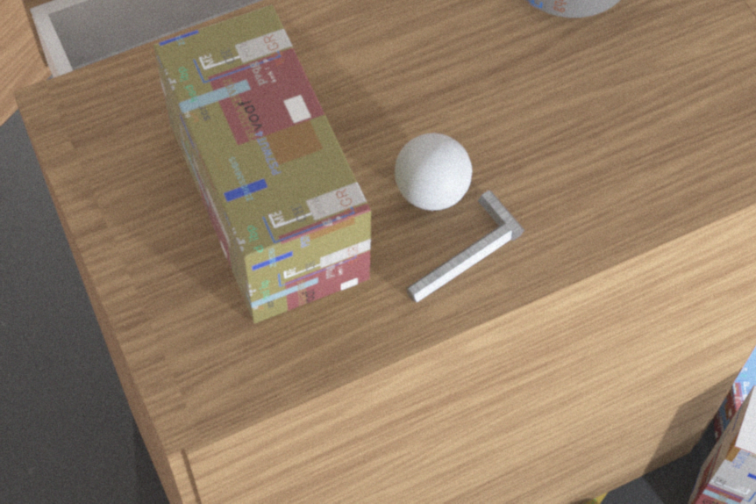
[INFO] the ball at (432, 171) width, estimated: 1.5 inches
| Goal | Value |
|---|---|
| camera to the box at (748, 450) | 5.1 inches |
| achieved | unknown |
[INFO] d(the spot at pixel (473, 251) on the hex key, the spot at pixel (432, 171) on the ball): 1.9 inches
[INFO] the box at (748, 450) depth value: 42.2 inches
